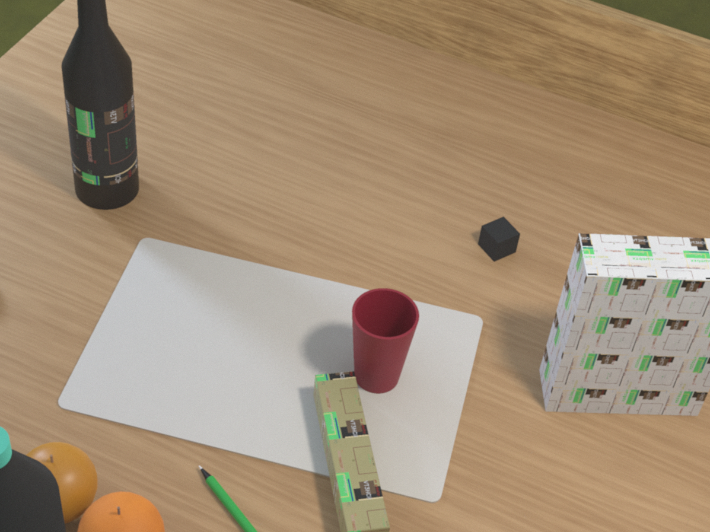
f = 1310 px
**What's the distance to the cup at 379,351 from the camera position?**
~132.4 centimetres

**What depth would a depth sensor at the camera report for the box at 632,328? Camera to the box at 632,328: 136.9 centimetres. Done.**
136.9 centimetres

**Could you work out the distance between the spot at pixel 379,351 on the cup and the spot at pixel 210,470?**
~21.9 centimetres

